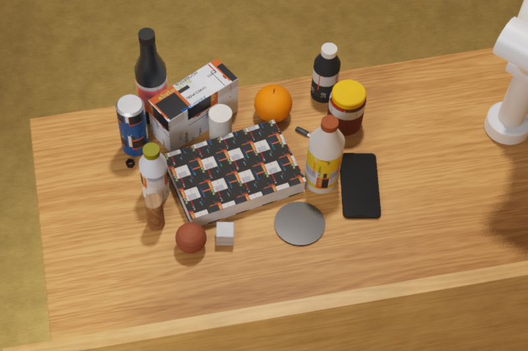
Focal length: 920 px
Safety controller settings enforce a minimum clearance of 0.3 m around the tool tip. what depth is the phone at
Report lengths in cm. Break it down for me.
Actual size ≈ 7.1 cm
Opposite edges: (340, 186), (378, 184)
Apparent size = √((378 - 340)² + (186 - 184)²) = 38 px
Distance from the camera = focal length · actual size / apparent size = 920 · 7.1 / 38 = 171.9 cm
